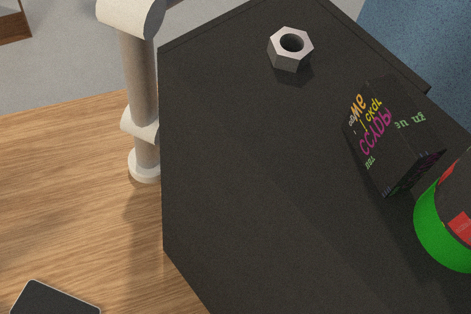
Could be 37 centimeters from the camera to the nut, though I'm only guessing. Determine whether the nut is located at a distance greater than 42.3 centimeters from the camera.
Yes

